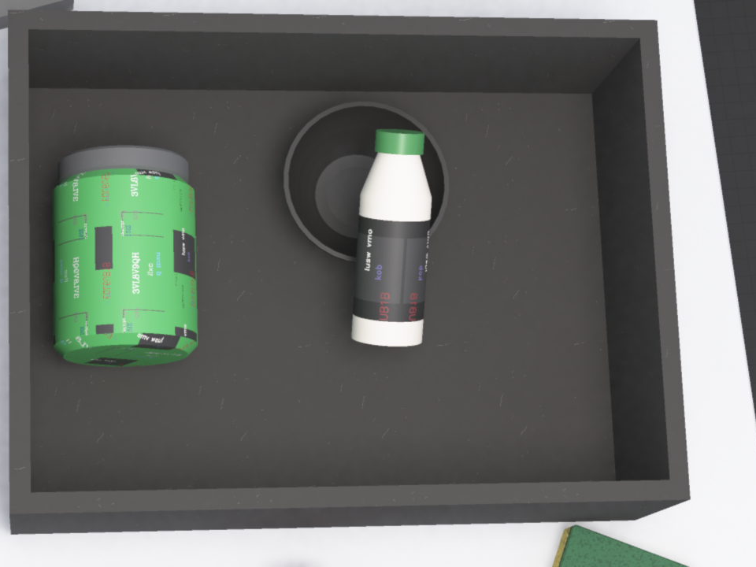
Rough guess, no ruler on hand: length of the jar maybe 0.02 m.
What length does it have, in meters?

About 0.14 m.

